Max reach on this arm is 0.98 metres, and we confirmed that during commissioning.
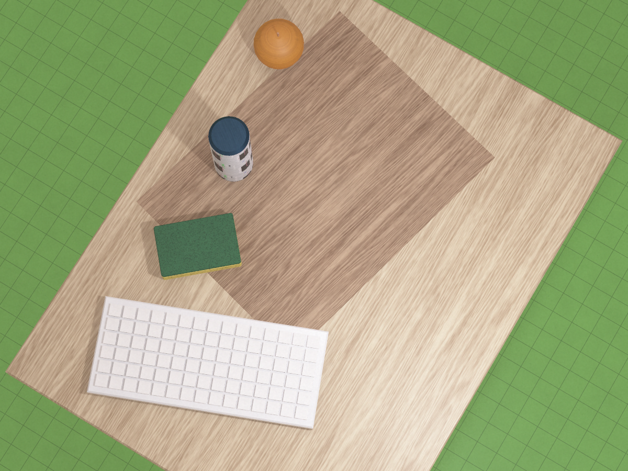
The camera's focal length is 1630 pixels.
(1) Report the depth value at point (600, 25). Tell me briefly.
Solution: Roughly 3.1 metres.
